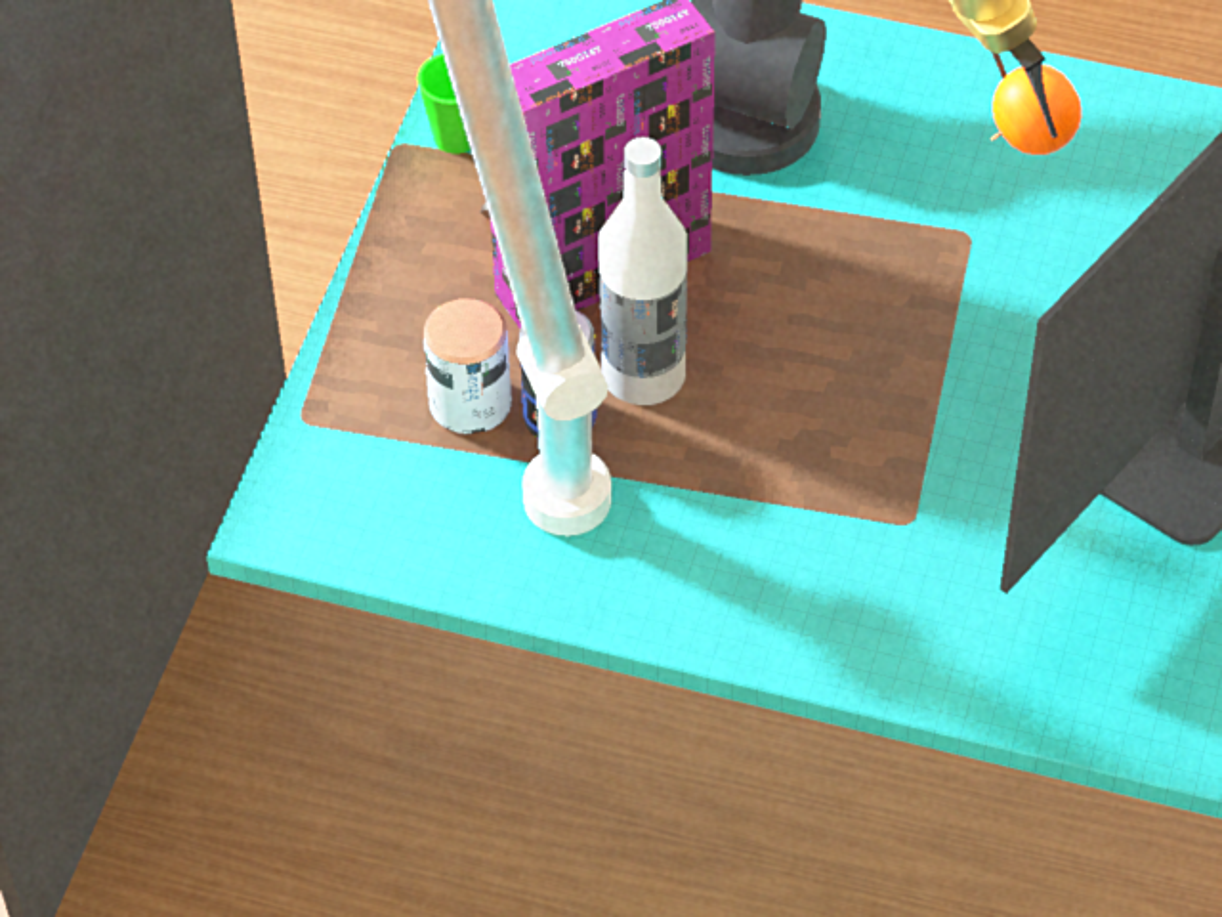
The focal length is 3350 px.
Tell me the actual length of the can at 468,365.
0.12 metres.
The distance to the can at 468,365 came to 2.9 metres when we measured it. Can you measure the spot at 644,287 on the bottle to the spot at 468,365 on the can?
0.17 metres.
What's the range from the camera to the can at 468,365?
2.9 metres.
